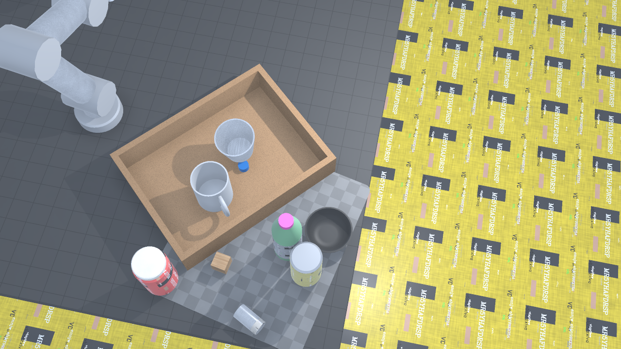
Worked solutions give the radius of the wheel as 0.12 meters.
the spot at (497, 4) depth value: 2.59 meters
